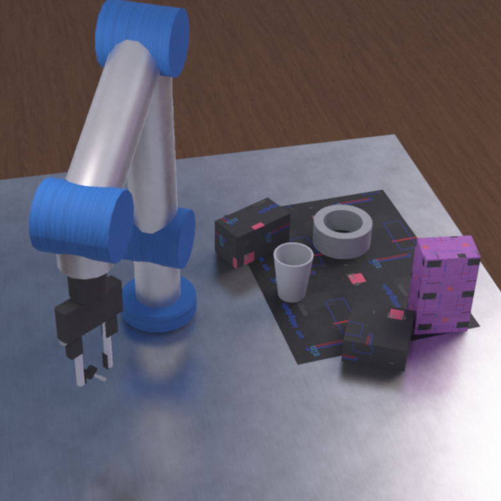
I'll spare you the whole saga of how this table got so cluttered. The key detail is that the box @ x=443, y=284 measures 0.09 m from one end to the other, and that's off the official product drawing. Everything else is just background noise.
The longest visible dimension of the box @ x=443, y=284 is 0.09 m.
